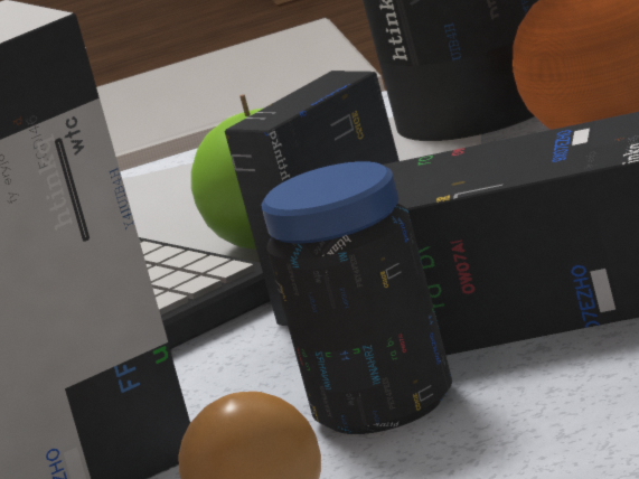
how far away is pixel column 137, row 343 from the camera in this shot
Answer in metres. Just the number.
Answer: 1.86
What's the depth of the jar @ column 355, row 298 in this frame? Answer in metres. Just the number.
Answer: 1.83
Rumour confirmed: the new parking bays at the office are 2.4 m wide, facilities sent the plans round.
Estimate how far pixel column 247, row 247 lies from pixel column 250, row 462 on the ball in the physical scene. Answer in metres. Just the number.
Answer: 0.36
